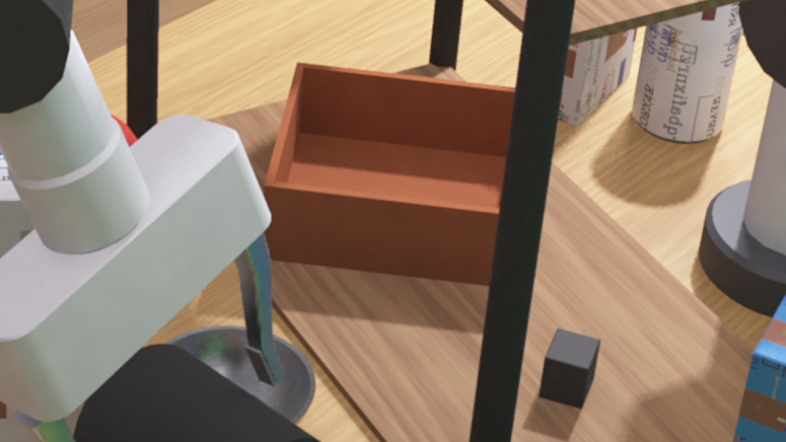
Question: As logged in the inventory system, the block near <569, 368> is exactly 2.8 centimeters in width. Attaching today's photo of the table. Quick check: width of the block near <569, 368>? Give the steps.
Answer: True size = 2.8 cm (given)
Answer: 2.8 cm
